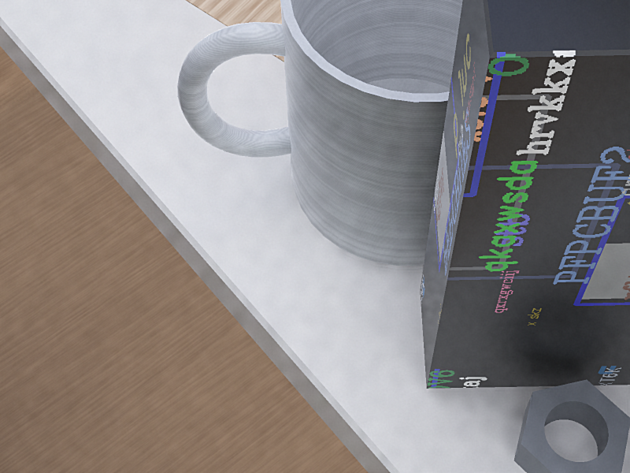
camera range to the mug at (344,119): 338mm
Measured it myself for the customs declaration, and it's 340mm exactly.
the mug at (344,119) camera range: 340mm
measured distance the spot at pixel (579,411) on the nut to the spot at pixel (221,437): 879mm
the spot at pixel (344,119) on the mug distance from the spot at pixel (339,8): 73mm
